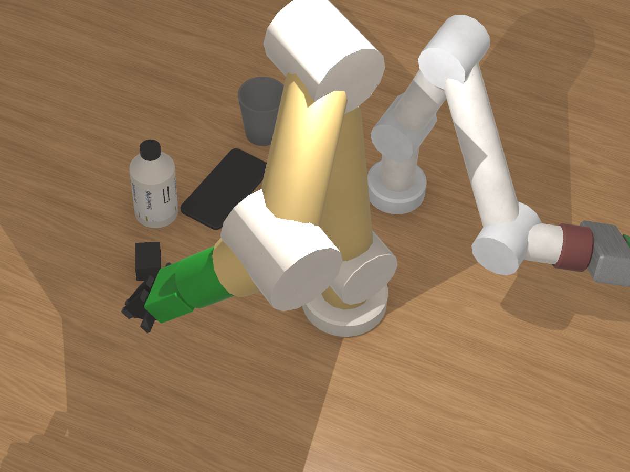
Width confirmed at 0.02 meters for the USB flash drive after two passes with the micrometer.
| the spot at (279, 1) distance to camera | 2.26 meters. |
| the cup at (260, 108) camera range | 2.06 meters. |
